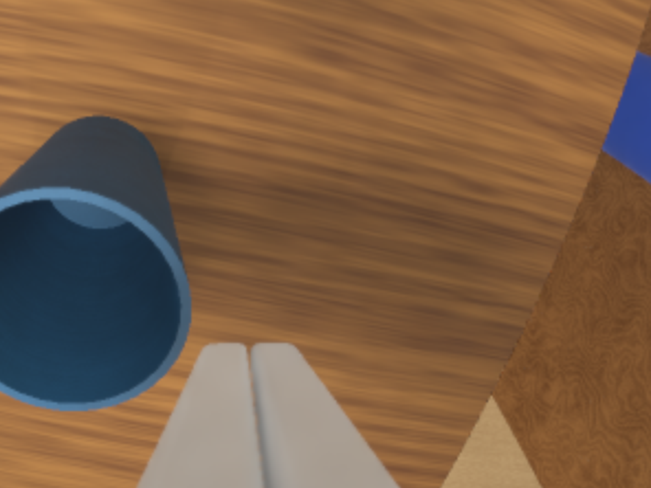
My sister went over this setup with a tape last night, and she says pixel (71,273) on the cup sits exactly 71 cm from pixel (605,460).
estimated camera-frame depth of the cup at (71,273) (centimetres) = 31.4
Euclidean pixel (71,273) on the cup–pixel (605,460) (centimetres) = 71
